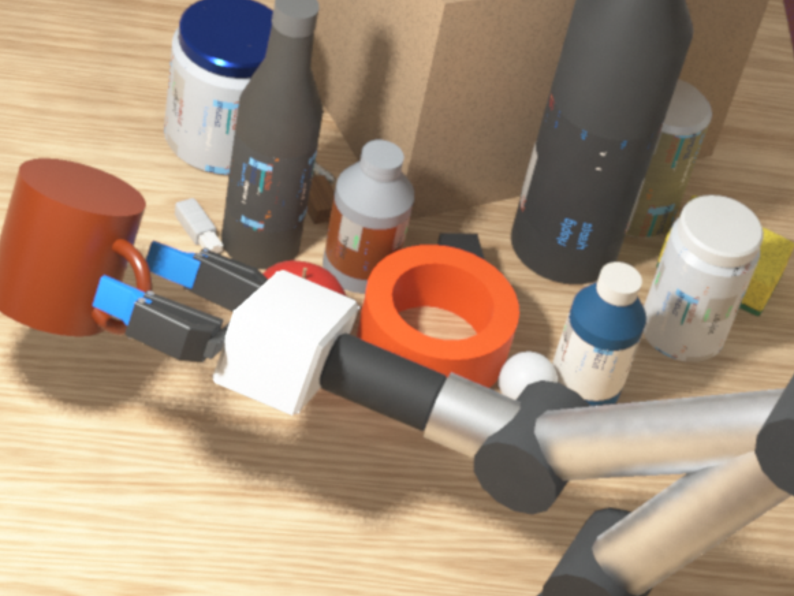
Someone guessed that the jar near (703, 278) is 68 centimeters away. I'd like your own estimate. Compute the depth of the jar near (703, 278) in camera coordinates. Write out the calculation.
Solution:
Physical span ≈ 6.6 cm
Edge pixels: (660, 262), (742, 295)
Apparent span = √((742 − 660)² + (295 − 262)²) = 88 px
Focal length ≈ 2070 px
Depth = focal length × physical span ÷ apparent span = 2070 × 6.6 ÷ 88 = 155.2 cm
